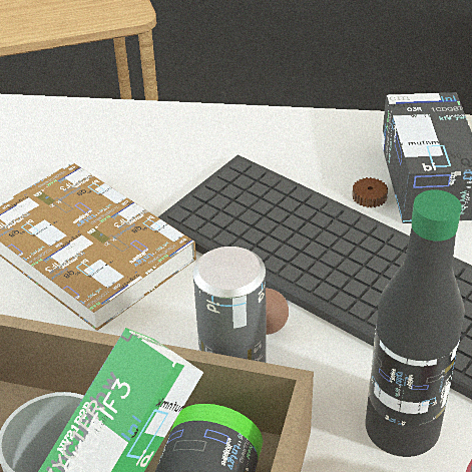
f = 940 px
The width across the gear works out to 0.035 metres.
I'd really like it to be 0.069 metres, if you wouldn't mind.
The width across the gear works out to 0.035 metres.
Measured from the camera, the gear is 0.944 metres away.
